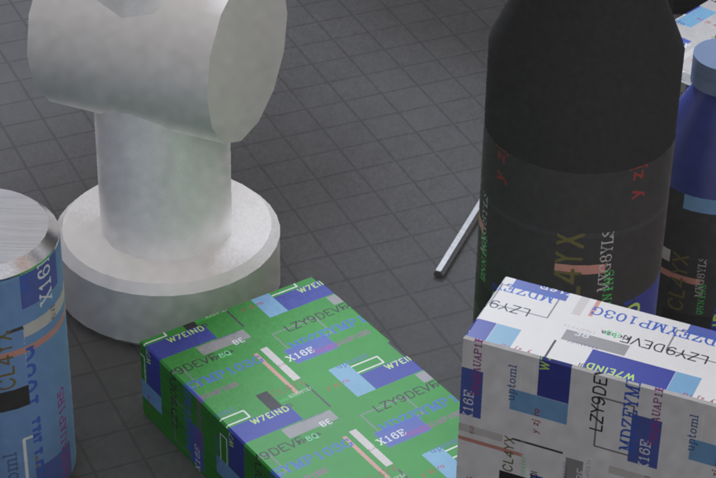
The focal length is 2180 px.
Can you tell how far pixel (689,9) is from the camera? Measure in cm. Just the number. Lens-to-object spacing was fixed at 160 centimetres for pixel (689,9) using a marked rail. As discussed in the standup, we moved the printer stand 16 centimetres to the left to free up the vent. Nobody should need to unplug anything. 160
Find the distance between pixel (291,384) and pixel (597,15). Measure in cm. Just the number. 26.1
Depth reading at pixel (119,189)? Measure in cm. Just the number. 122.9
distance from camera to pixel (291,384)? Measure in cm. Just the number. 114.2
